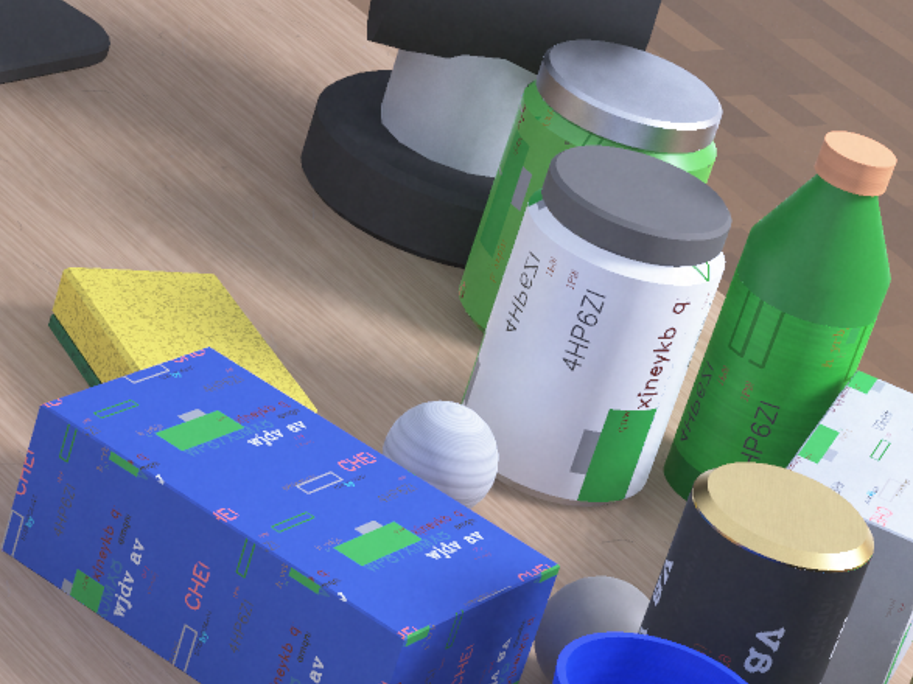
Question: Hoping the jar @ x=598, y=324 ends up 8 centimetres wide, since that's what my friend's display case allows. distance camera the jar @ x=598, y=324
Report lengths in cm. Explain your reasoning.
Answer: Physical size ≈ 8.0 cm
Edge pixels: (498, 294), (690, 359)
Size in the image = sqrt((690 - 498)^2 + (359 - 294)^2) = 203 px
Focal length ≈ 3870 px
Distance from the camera = focal length * physical size / size in the image = 3870 * 8.0 / 203 = 152.5 cm
